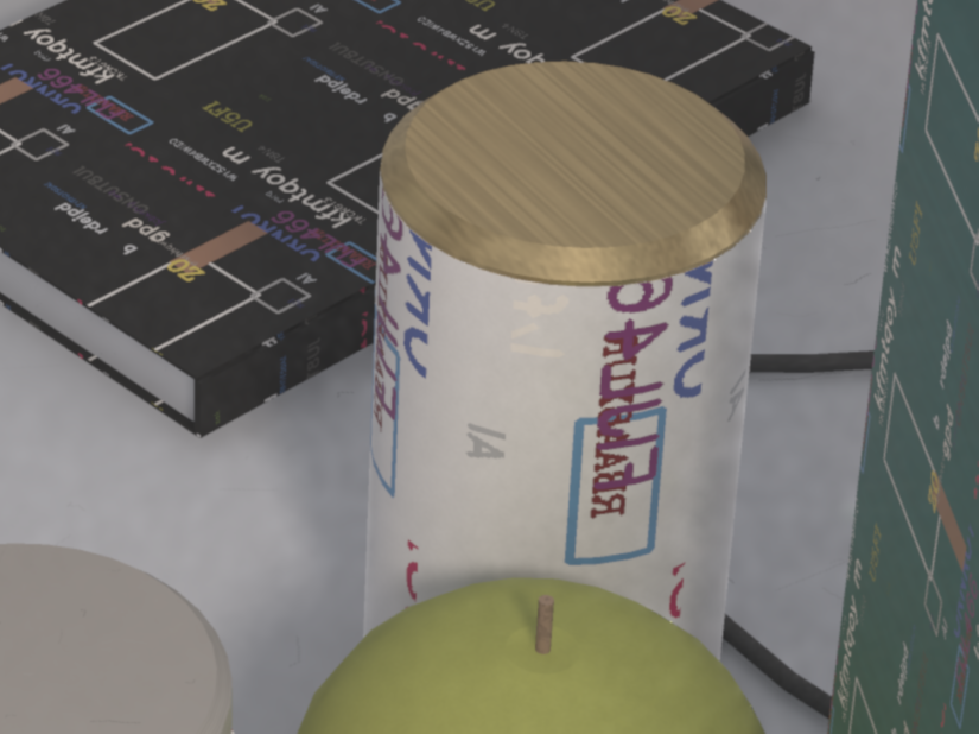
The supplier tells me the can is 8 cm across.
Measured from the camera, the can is 82.2 cm away.
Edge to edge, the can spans 8 cm.
